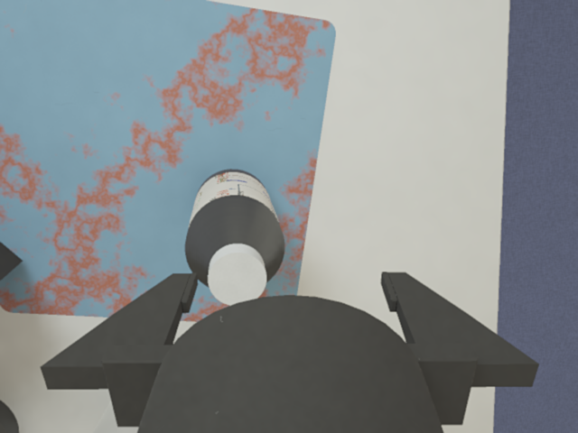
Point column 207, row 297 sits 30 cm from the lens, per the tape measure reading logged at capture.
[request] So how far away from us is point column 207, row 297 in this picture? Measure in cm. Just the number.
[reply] 30
